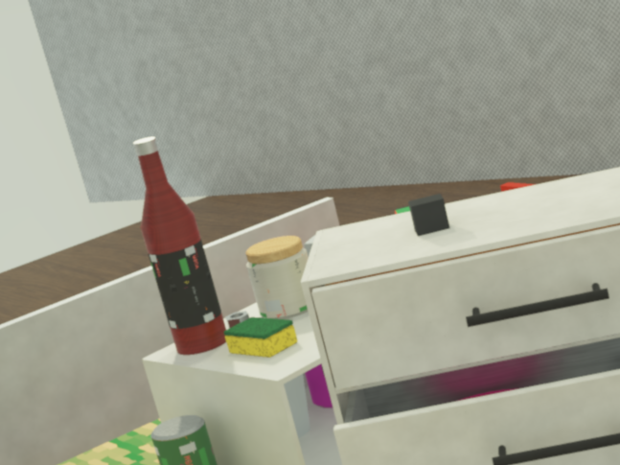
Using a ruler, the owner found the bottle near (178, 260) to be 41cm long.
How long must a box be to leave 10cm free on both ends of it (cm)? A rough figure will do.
61cm
